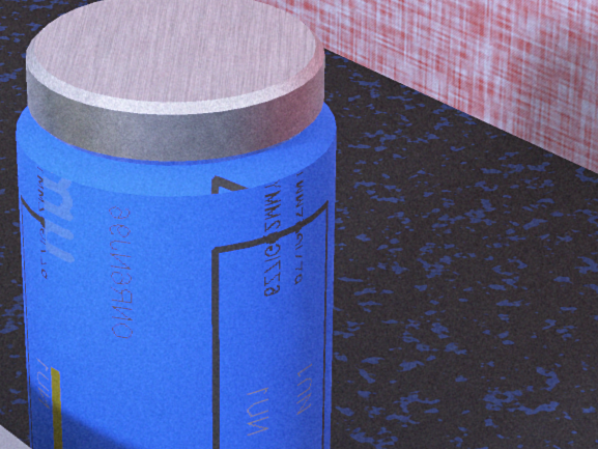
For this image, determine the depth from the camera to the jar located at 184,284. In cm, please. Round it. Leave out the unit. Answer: 56
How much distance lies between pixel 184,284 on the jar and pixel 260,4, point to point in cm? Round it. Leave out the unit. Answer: 7
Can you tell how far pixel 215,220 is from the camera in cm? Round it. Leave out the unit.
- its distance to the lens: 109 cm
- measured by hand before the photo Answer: 109
